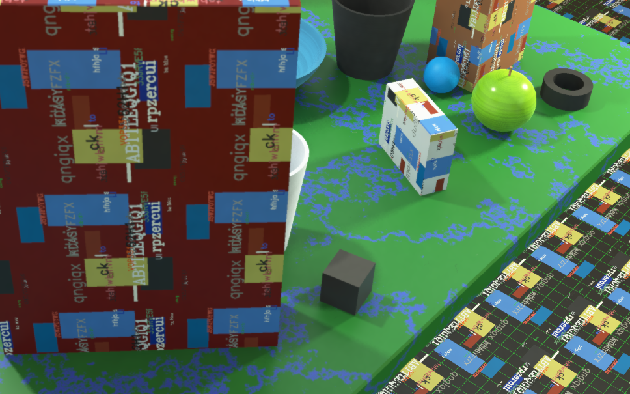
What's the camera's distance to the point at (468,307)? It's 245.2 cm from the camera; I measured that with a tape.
245.2 cm.
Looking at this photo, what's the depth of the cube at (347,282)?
114.1 cm.
